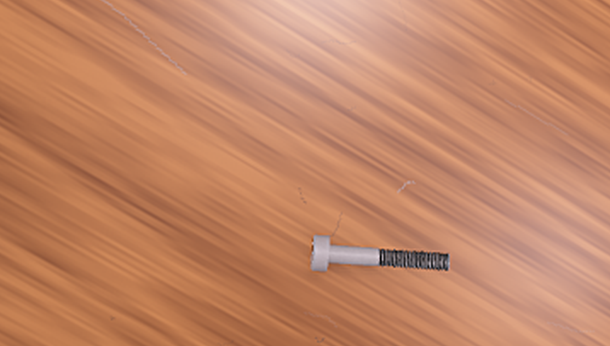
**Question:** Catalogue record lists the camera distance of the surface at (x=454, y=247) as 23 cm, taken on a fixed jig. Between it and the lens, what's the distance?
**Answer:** 23 cm.

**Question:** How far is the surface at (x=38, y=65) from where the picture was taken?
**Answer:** 22.6 cm.

